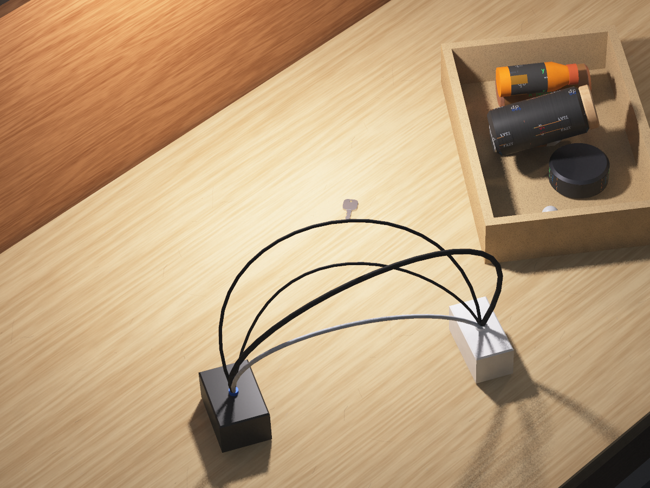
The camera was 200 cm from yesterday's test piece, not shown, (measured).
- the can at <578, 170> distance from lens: 307 cm.
